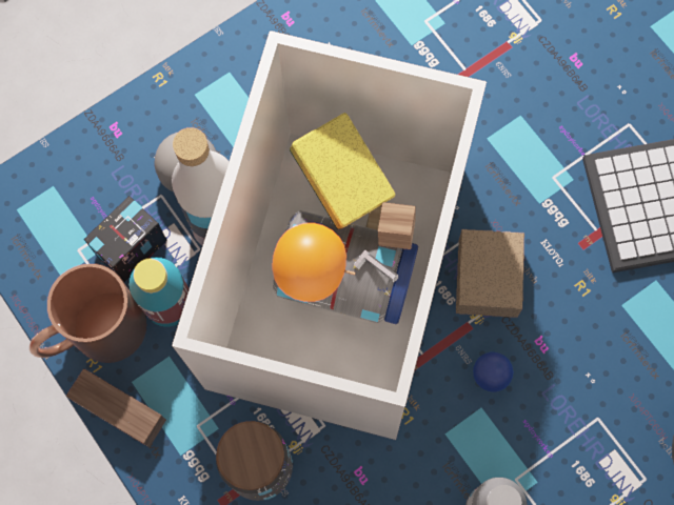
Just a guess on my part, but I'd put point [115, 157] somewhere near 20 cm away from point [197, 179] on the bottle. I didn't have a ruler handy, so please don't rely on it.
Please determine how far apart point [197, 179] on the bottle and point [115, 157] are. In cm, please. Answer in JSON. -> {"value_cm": 23.5}
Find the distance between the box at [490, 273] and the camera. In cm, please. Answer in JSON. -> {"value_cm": 116.7}
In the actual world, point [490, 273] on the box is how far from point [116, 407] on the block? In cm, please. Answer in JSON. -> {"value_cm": 39.6}
